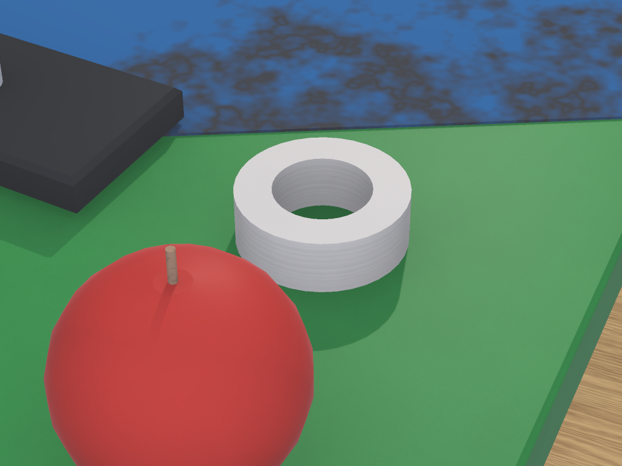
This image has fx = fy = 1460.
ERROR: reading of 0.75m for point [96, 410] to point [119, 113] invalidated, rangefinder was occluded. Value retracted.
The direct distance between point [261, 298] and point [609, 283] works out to 0.148m.
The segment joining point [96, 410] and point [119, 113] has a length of 0.173m.
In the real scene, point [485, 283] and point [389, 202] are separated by 0.039m, point to point.
